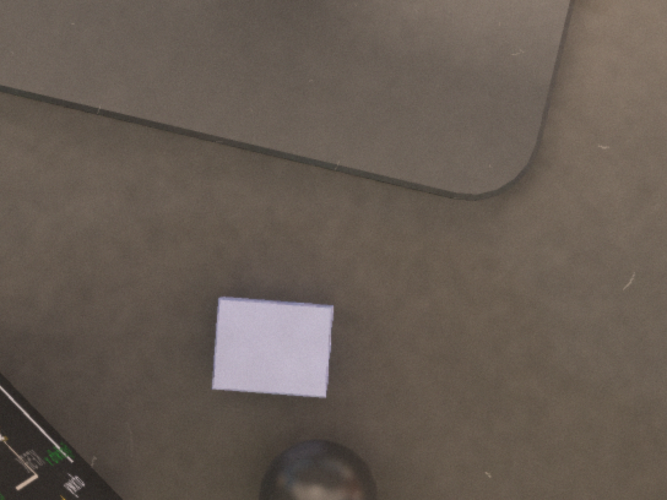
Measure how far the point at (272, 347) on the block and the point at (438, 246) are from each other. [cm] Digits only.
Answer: 7.2
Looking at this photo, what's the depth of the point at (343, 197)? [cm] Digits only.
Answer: 60.1
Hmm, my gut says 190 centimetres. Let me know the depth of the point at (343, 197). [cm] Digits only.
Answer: 60.1
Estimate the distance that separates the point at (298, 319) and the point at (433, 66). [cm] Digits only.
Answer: 10.3
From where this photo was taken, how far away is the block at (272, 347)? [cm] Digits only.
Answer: 58
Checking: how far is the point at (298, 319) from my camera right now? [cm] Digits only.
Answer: 58
